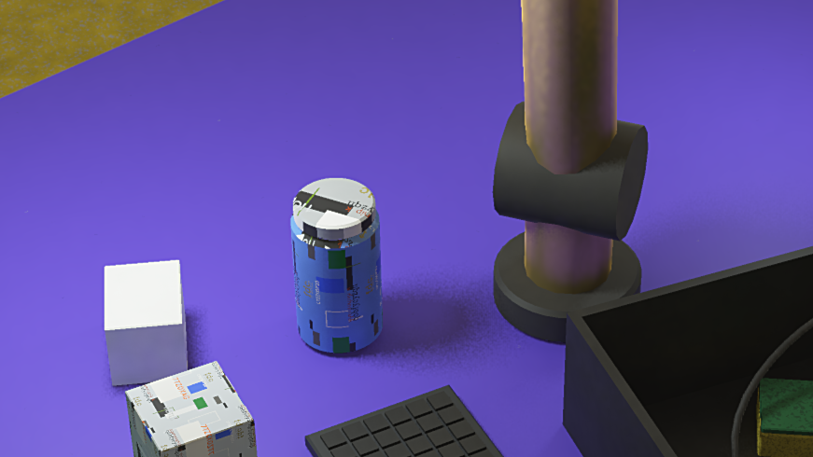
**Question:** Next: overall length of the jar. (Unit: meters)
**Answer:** 0.15 metres

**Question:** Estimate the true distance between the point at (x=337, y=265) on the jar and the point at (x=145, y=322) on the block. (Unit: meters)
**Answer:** 0.16 metres

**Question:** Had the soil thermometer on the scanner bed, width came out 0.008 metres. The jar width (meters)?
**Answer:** 0.07 metres

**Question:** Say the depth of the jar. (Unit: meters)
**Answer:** 1.74 metres

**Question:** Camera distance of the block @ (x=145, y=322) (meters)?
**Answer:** 1.75 metres

